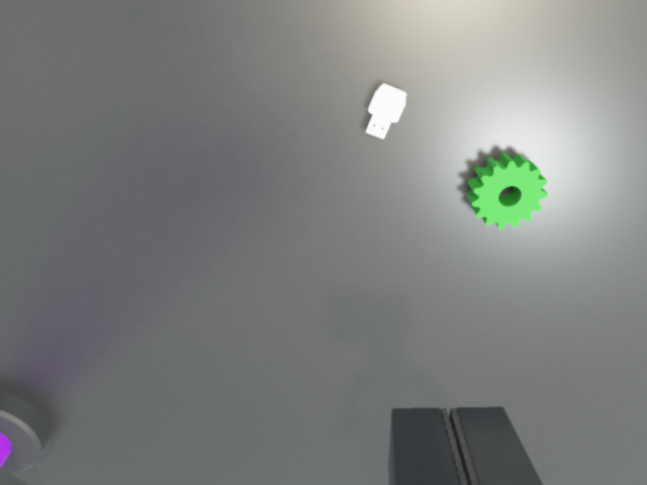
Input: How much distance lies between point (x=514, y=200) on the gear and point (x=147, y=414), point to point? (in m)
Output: Roughly 0.355 m
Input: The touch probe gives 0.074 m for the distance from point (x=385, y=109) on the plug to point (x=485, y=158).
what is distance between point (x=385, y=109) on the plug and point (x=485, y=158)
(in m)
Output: 0.074 m
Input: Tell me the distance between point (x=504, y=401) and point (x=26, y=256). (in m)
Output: Roughly 0.398 m
